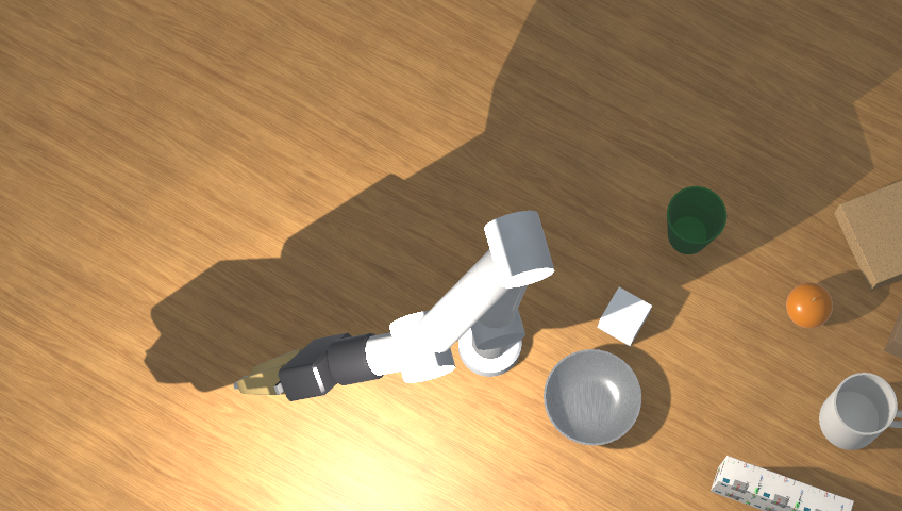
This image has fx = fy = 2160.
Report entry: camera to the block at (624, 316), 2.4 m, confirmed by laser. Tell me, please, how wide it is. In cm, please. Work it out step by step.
Depth = 240.0 cm (from the question)
Edges: (608, 307), (641, 326)
Size in pixels = √((641 − 608)² + (326 − 307)²) = 38 px
Actual size = depth × size in pixels ÷ focal length = 240.0 × 38 ÷ 2160 = 4.2 cm
